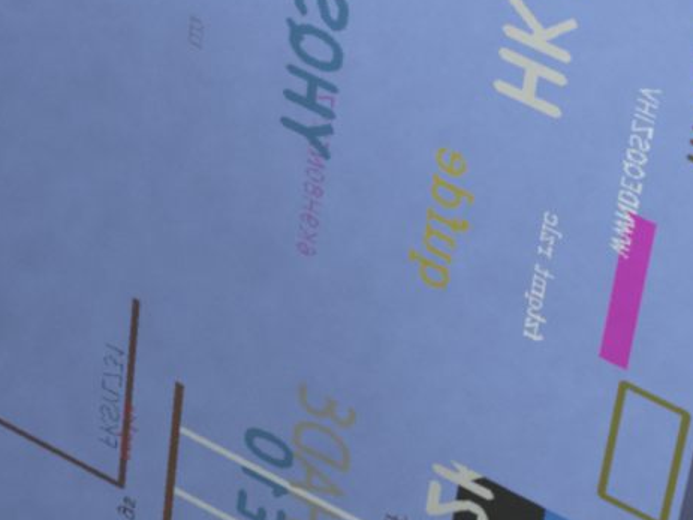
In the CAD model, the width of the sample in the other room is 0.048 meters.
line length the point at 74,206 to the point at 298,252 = 0.021 meters.
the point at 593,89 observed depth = 0.266 meters.
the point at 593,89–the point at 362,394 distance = 0.041 meters.
